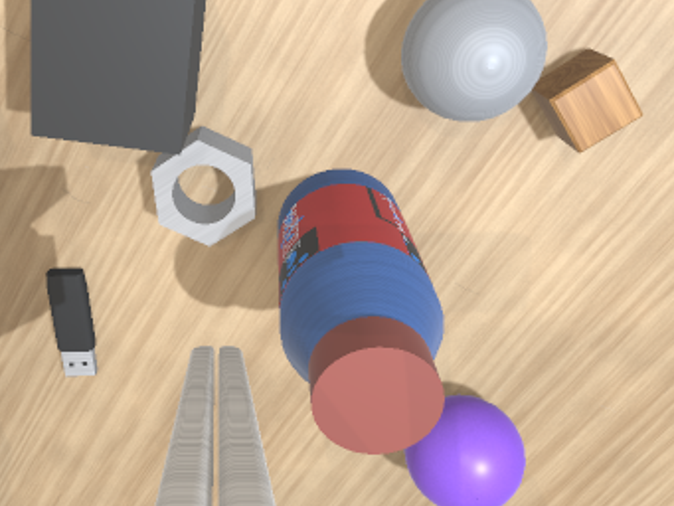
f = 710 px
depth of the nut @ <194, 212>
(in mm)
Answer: About 236 mm
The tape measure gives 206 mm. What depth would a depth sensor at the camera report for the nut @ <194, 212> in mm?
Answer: 206 mm
